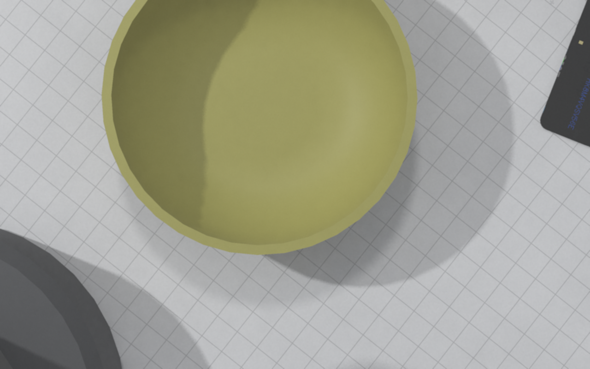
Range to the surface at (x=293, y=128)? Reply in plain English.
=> The camera is 33.2 cm from the surface at (x=293, y=128).
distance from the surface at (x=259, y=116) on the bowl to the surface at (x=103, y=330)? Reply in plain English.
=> Approximately 8.6 cm.
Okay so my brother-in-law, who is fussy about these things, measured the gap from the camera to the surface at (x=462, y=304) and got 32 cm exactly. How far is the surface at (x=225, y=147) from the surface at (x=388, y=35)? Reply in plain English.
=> I get 6.2 cm.
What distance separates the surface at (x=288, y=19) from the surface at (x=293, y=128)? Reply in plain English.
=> I get 3.4 cm.
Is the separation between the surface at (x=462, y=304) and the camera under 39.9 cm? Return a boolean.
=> True
